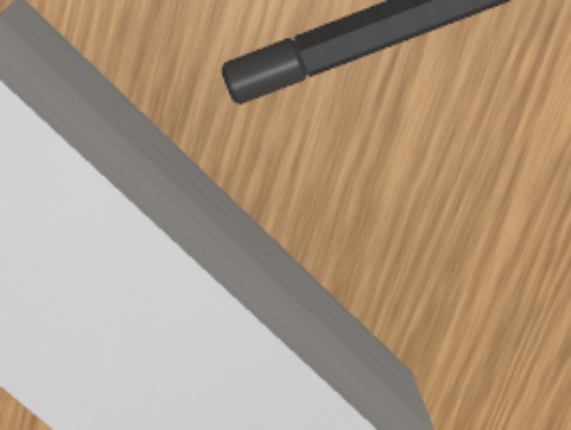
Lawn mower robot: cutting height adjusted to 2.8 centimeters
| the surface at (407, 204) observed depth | 19.8 centimeters |
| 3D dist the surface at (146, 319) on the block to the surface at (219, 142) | 4.7 centimeters |
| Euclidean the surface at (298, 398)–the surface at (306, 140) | 5.3 centimeters |
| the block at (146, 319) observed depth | 15.5 centimeters |
